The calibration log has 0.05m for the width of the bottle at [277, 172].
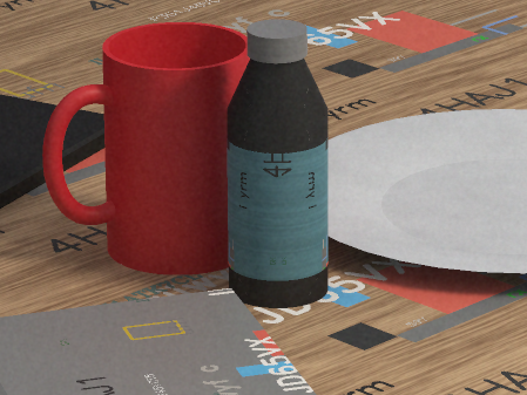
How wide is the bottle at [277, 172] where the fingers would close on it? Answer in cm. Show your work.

Actual size ≈ 5.0 cm (from the question)
There's nothing to calculate: the width is 5.0 cm.
